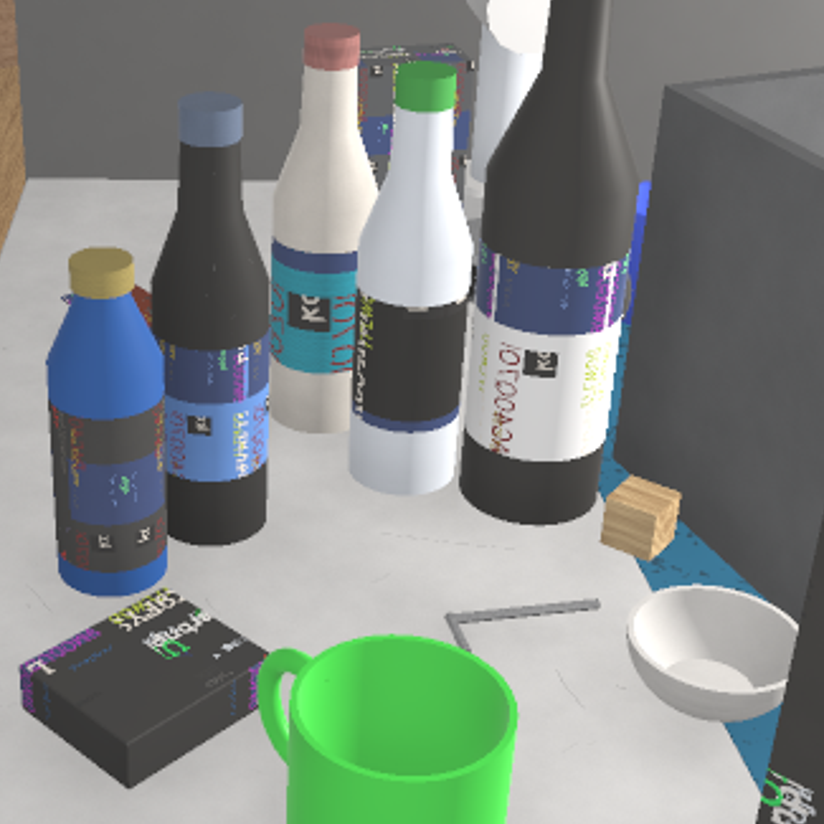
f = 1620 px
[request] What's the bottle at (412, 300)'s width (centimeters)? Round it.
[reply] 6 cm.
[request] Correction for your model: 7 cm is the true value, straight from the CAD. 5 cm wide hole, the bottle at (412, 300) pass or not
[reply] No.
